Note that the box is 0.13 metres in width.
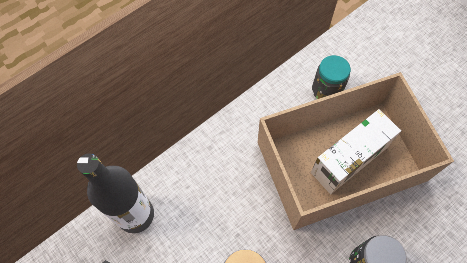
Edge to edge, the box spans 0.13 metres.
